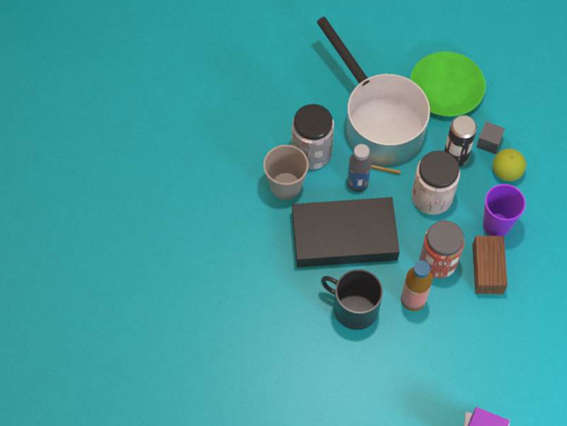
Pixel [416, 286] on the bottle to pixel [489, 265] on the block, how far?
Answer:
I get 0.19 m.
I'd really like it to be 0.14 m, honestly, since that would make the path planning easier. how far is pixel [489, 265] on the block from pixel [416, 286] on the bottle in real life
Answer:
Somewhere around 0.19 m.
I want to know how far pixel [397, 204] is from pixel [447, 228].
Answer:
Around 0.19 m.
